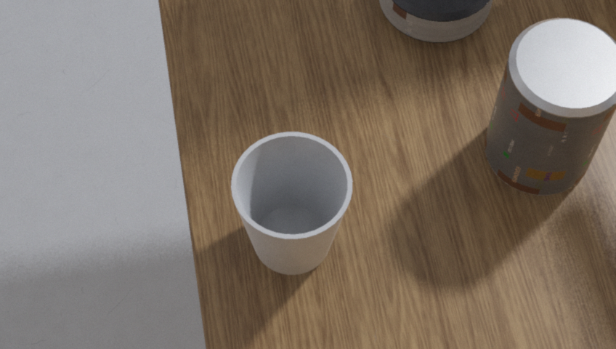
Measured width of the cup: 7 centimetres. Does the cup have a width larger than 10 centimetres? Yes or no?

No.

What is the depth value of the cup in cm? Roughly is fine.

74 centimetres.

